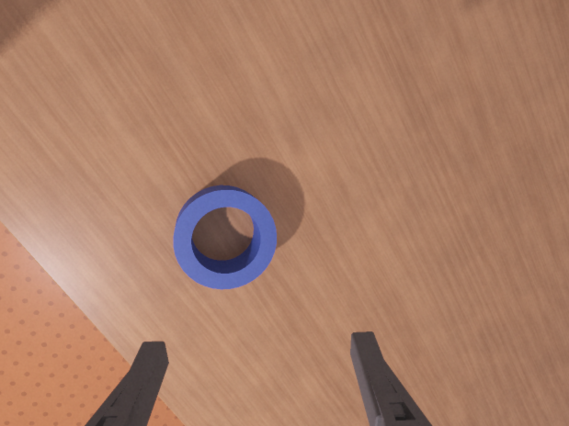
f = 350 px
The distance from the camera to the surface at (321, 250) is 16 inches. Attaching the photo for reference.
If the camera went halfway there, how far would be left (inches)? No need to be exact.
That comes to 8 inches.
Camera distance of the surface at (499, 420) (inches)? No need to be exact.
21 inches from the camera.
